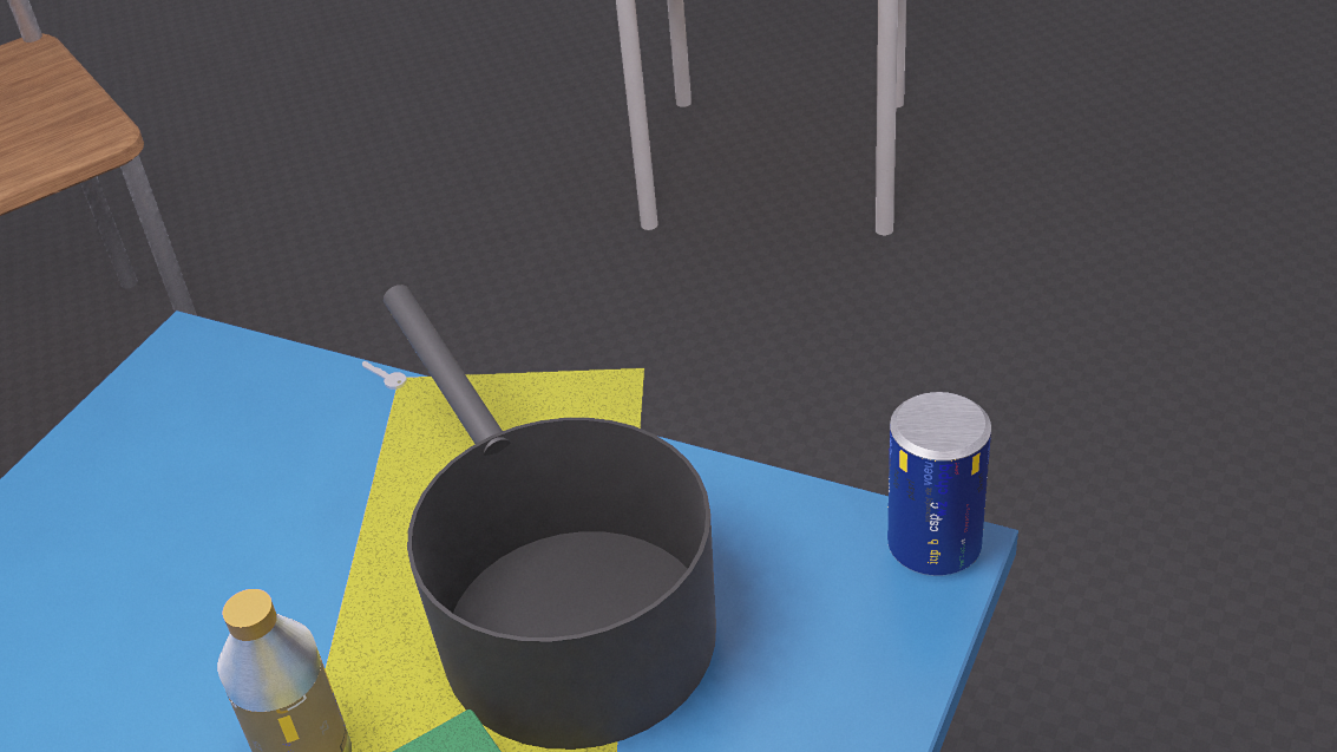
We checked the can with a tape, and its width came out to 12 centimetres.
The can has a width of 12 centimetres.
